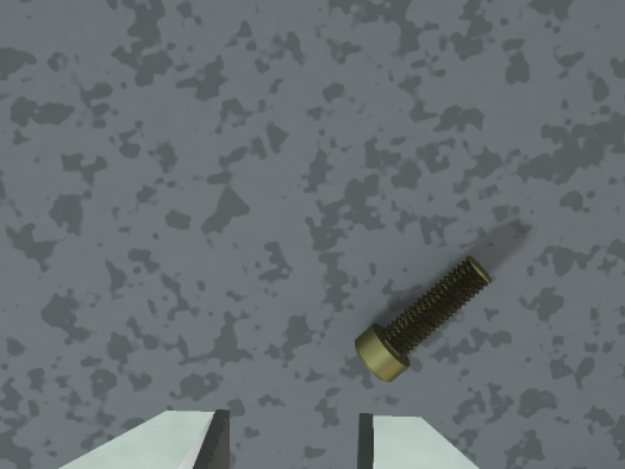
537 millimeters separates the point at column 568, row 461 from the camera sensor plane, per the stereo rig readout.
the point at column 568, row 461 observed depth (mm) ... 537
